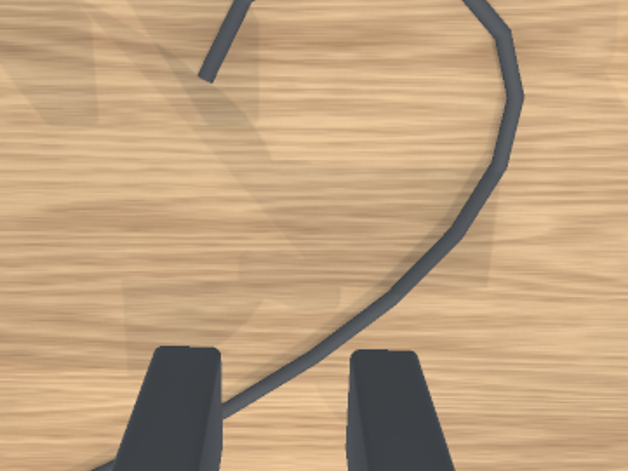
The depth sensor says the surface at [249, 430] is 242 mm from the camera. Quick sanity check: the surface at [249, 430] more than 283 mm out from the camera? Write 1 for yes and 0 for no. 0
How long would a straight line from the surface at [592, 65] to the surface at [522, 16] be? about 25 mm
